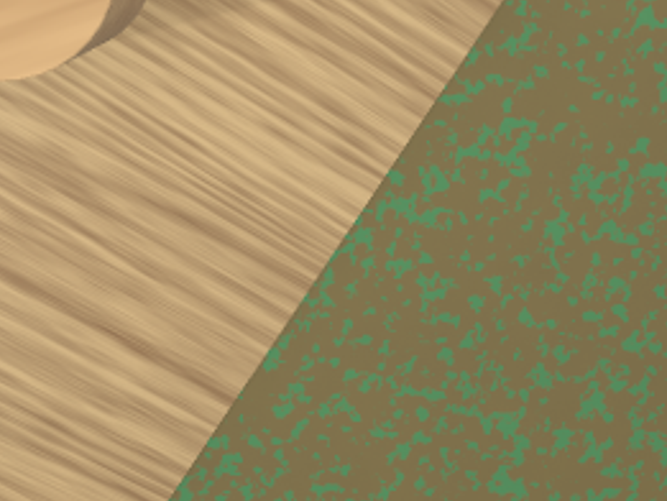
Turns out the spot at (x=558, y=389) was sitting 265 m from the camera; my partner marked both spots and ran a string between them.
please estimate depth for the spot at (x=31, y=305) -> 236 mm
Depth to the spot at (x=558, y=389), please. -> It looks closer to 265 mm, so I'd double-check that 265 m.
